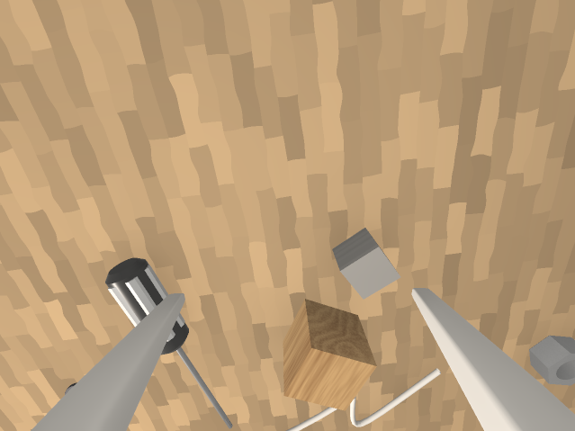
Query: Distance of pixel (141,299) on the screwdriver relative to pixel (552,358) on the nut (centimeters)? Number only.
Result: 23.4
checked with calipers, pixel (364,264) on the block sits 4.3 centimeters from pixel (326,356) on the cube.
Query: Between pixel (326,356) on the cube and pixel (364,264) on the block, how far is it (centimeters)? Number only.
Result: 4.3
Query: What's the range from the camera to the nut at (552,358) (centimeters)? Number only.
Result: 15.1
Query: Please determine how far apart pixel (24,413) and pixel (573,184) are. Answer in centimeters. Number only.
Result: 32.8
